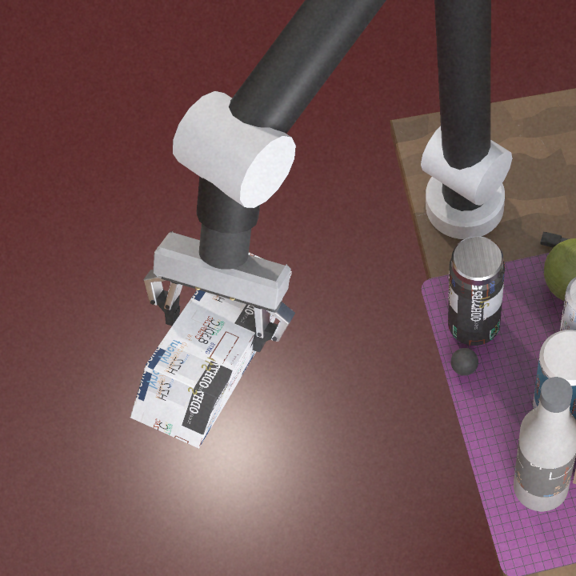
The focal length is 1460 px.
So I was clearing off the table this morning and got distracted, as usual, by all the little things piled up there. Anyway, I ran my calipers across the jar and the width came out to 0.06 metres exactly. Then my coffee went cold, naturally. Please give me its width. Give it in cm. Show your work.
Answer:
Physical size = 6.0 cm (from the question)
So the width is 6.0 cm.
